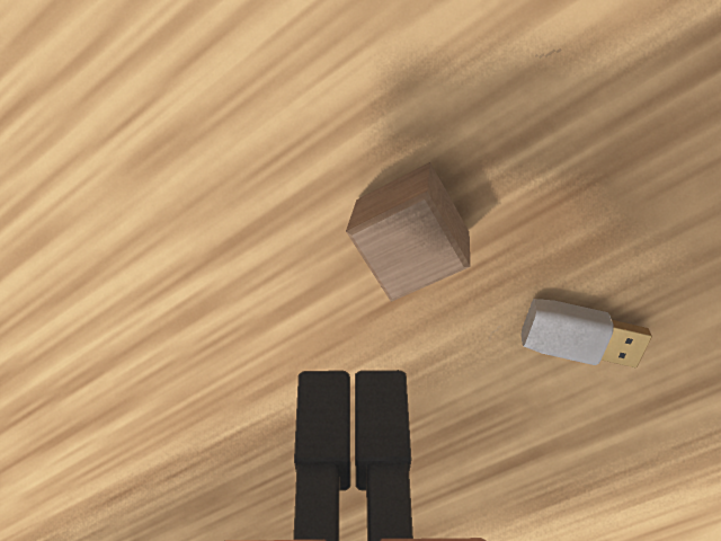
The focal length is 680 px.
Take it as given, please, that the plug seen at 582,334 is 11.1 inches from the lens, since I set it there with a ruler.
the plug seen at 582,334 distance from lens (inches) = 11.1
